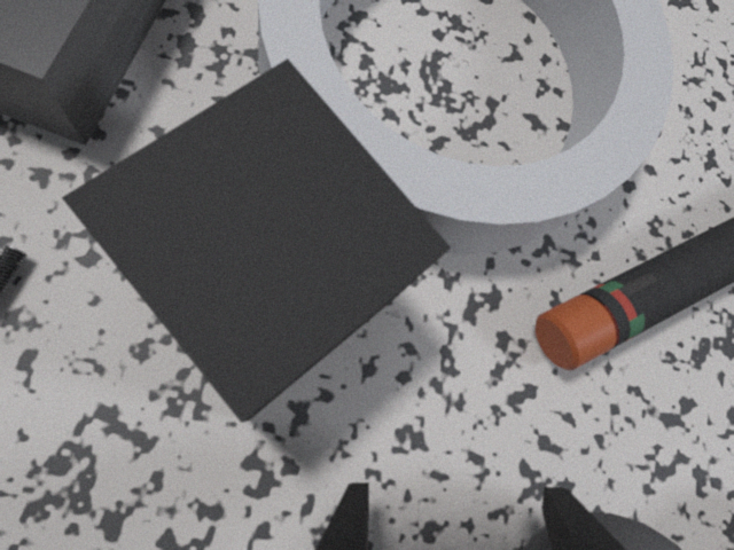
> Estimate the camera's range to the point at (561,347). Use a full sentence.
Along the camera's viewing axis, the point at (561,347) is 13.1 centimetres out.
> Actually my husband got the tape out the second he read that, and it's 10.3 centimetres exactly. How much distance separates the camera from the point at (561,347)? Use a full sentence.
Measured from the camera, the point at (561,347) is 10.3 centimetres away.
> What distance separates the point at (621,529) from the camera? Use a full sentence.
The point at (621,529) sits 8.2 centimetres from the camera.
